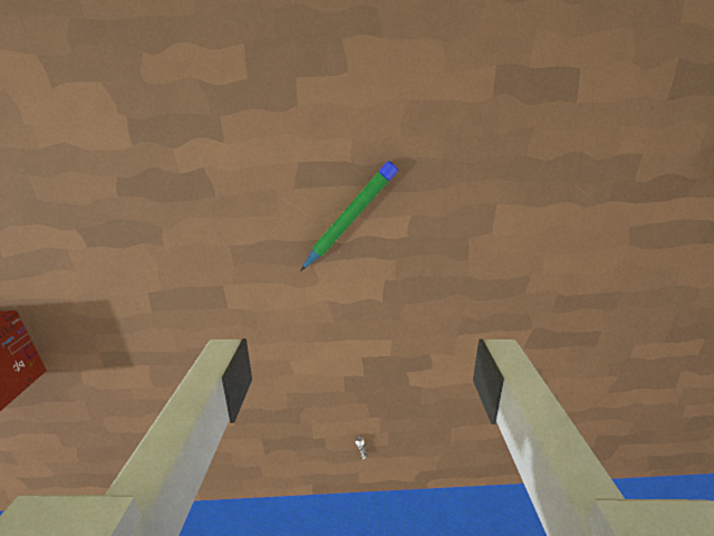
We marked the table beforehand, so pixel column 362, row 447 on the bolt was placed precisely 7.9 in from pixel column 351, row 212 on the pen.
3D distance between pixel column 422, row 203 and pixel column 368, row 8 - 4.2 in
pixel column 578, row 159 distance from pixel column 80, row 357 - 14.3 in
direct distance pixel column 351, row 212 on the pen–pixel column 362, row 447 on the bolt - 7.9 in
